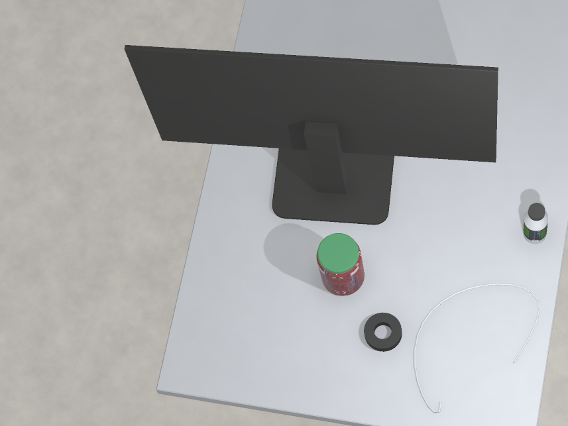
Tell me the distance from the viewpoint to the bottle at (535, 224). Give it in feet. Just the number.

10.6

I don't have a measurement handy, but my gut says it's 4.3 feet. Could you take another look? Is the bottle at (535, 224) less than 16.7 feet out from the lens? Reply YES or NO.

YES

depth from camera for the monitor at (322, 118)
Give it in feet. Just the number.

10.2

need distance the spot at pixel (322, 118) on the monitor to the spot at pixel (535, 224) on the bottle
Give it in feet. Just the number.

1.4

